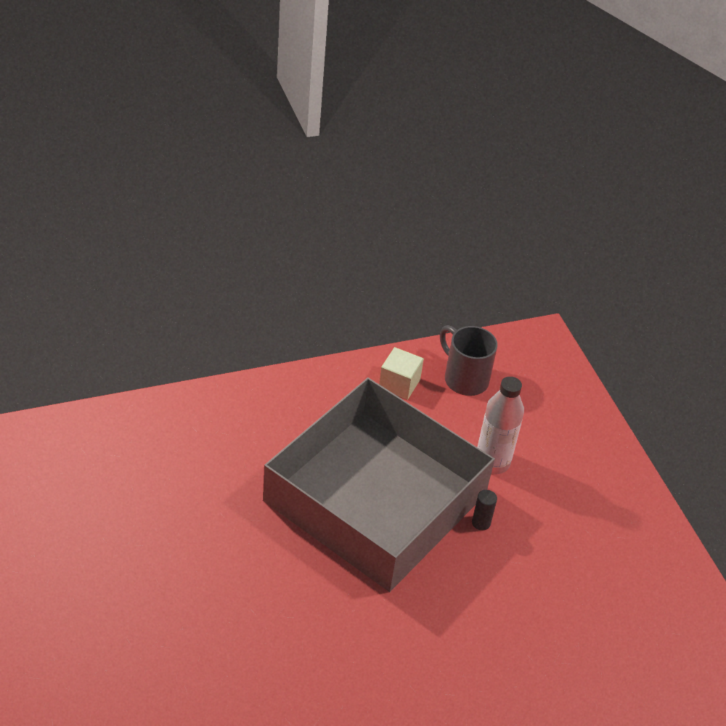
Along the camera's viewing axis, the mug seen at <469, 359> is 1.94 metres out.
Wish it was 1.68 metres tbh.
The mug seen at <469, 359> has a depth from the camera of 1.94 metres.
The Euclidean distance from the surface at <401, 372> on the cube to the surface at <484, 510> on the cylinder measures 0.28 metres.
